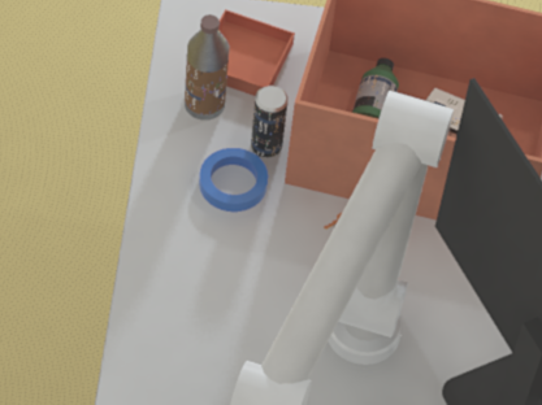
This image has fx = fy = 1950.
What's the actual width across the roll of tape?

0.4 feet.

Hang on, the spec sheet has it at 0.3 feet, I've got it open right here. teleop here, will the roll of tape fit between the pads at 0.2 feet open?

No.

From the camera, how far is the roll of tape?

8.6 feet.

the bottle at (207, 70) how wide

0.2 feet.

